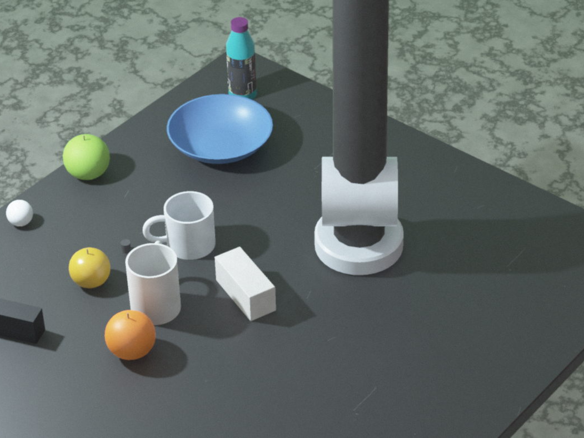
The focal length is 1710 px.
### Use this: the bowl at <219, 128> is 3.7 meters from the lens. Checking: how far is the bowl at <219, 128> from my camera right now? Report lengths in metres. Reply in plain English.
It's 3.7 meters away.

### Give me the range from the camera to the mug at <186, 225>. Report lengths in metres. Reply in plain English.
The depth is 3.3 meters.

